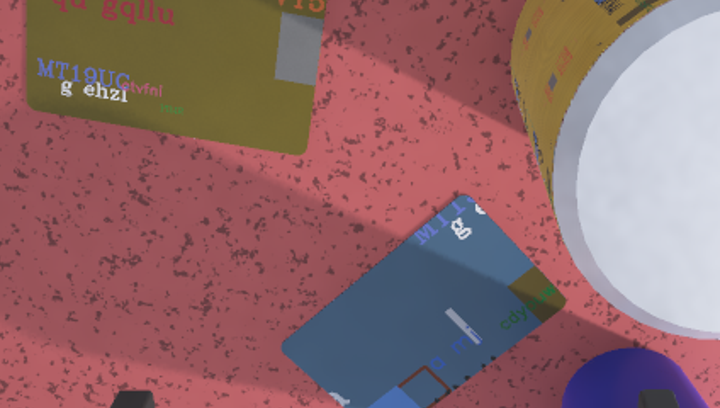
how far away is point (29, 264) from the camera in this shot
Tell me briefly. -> I'd say 30.6 cm.
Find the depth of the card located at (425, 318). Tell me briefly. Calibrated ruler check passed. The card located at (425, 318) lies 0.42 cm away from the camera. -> Roughly 30.1 cm. The 0.42 cm figure must have the wrong number or unit.
